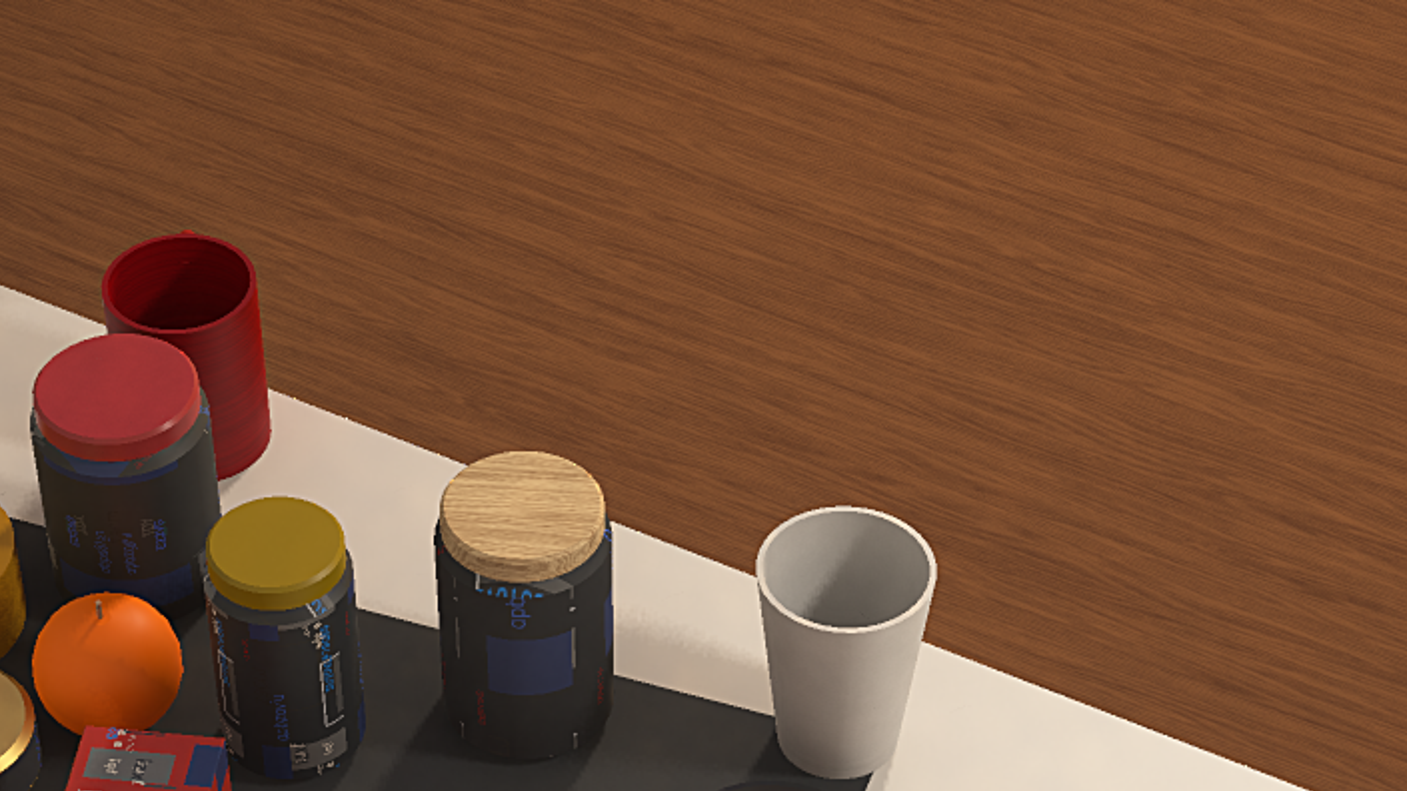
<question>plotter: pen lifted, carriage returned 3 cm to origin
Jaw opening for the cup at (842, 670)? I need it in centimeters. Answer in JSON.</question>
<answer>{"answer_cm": 7}</answer>
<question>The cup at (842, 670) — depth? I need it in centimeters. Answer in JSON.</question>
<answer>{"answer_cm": 173}</answer>
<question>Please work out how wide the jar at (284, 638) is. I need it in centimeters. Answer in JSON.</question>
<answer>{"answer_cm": 7}</answer>
